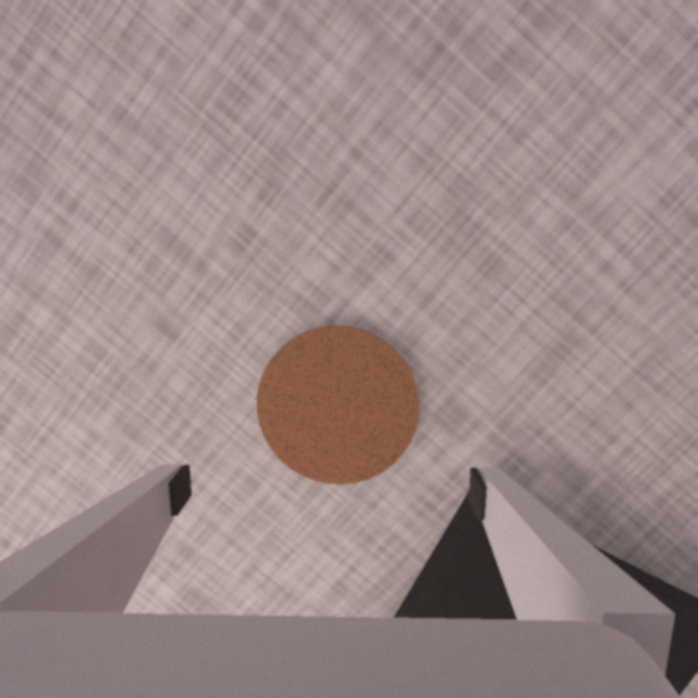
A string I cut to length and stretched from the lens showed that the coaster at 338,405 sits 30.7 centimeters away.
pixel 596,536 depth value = 31.5 centimeters
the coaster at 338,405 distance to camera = 30.7 centimeters
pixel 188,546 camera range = 33.6 centimeters
